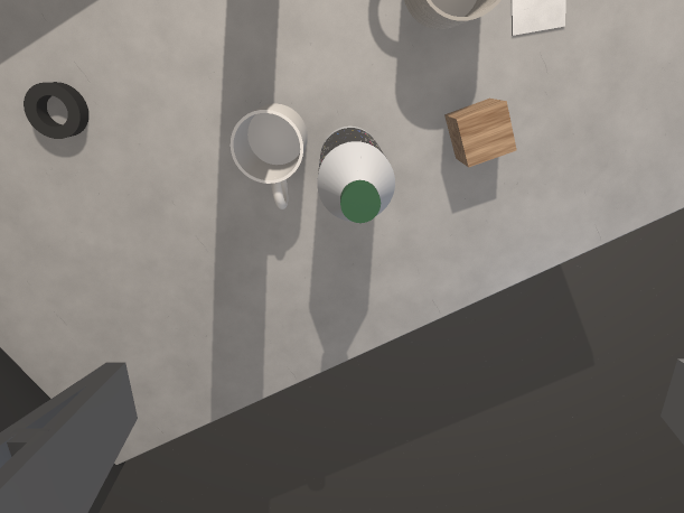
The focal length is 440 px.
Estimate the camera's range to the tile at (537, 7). 45.5 cm
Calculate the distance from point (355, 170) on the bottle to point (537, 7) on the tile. 28.9 cm
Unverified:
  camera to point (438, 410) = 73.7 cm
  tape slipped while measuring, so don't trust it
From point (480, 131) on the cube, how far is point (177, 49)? 32.7 cm
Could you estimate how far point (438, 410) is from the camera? 143.5 cm
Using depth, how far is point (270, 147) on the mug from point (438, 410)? 118.5 cm
